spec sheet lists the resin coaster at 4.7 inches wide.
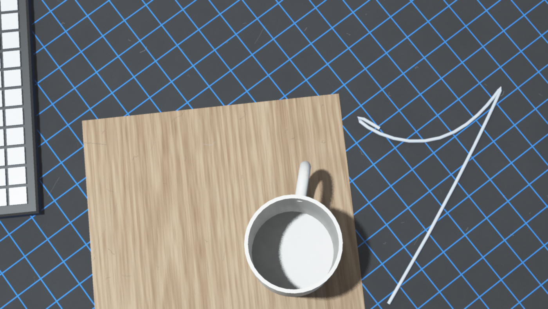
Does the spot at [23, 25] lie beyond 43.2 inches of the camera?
no

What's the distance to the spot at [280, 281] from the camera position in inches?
33.6 inches from the camera.

